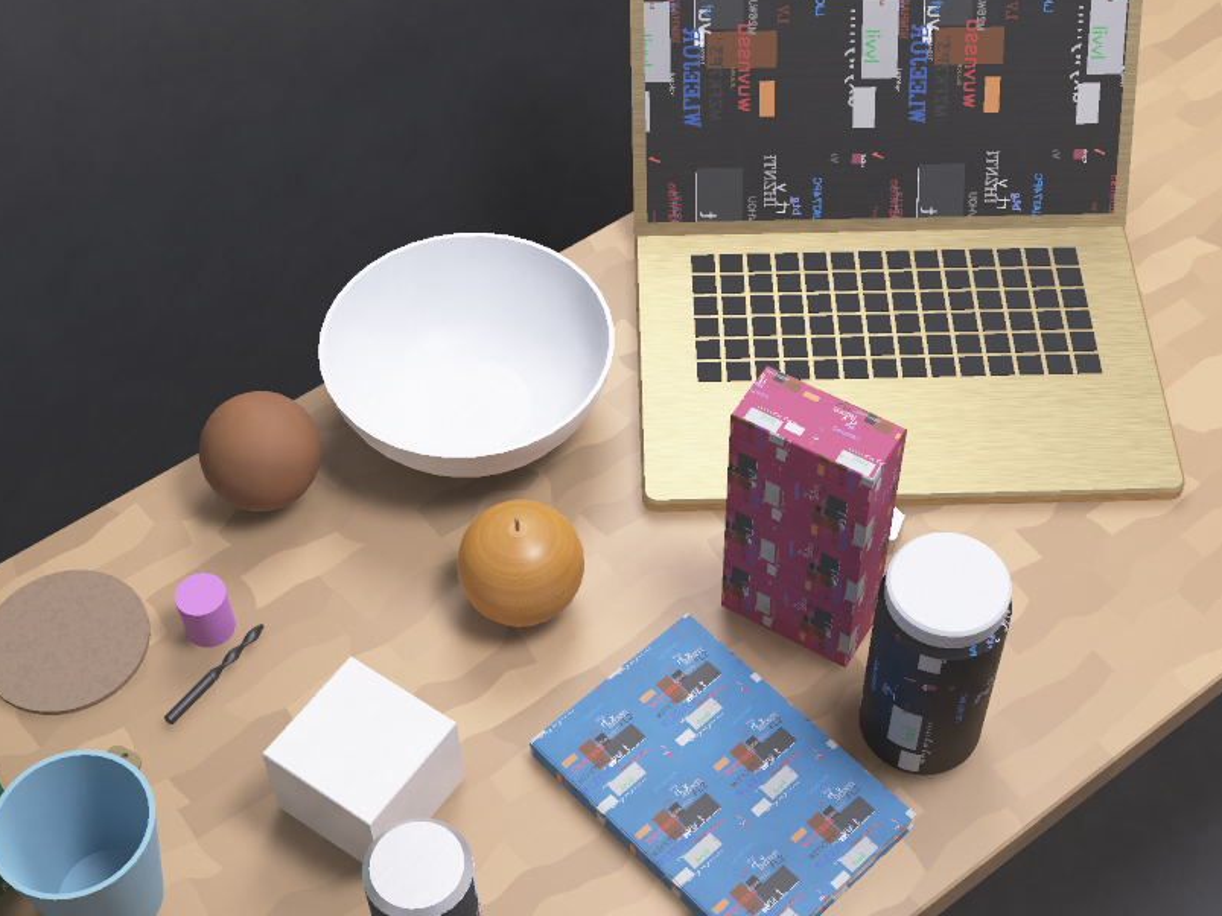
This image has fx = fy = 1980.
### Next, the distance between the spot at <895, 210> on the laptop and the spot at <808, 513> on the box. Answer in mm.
roughly 357 millimetres

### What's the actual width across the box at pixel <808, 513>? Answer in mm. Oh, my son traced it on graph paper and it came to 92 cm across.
92 cm can't be right. It looks like about 92 millimetres.

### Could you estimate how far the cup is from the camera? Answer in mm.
Roughly 1072 millimetres from the viewpoint.

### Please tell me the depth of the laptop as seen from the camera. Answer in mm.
Roughly 1360 millimetres.

